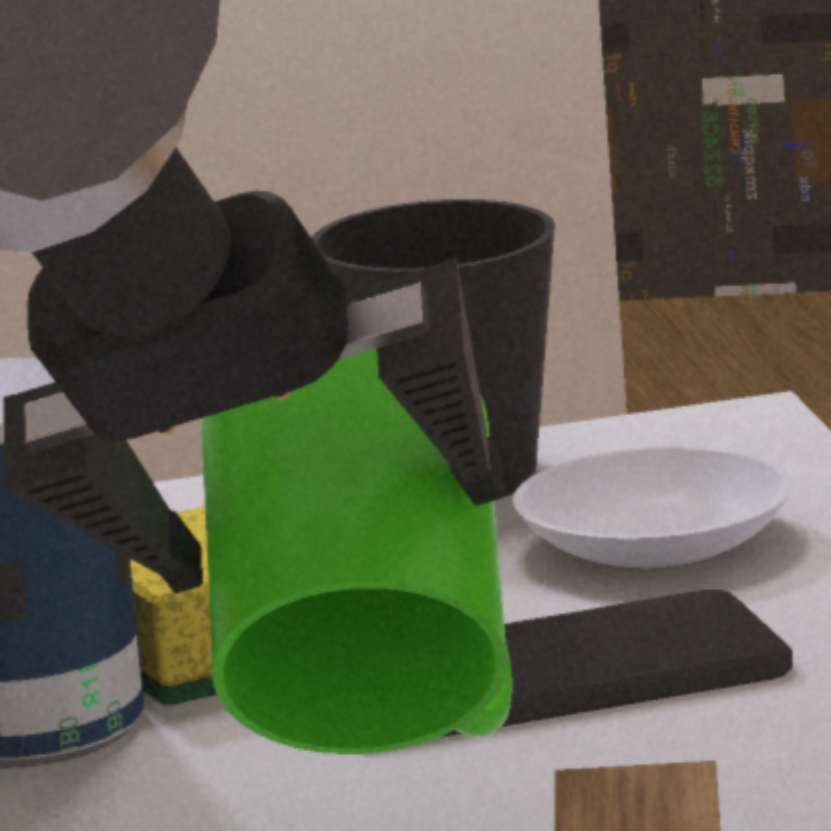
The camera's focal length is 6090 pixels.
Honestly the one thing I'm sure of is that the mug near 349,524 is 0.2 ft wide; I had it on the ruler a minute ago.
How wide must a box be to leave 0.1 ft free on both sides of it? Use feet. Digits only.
0.4
